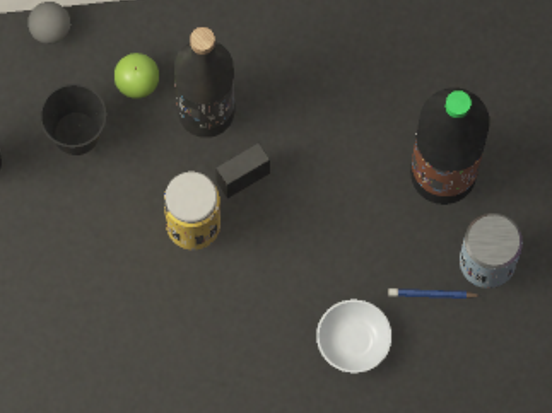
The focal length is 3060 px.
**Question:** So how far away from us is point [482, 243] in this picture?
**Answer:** 3.92m.

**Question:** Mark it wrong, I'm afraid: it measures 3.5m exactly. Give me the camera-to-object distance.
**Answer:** 3.5m.

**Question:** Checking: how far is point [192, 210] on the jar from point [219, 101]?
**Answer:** 0.13m.

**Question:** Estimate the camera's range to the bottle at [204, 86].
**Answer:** 3.46m.

